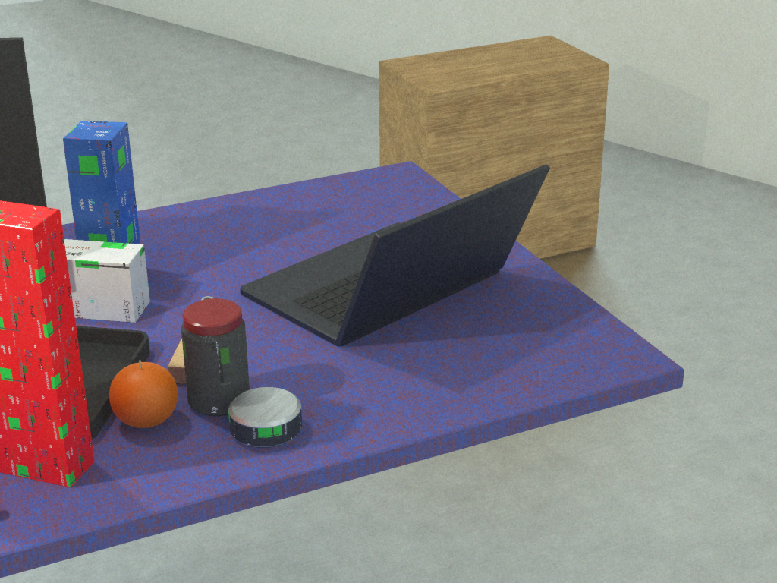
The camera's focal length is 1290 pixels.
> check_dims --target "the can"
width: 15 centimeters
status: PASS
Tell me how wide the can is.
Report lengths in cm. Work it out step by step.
Real size ~ 15.0 cm (given)
There's nothing to calculate: the width is 15.0 cm.
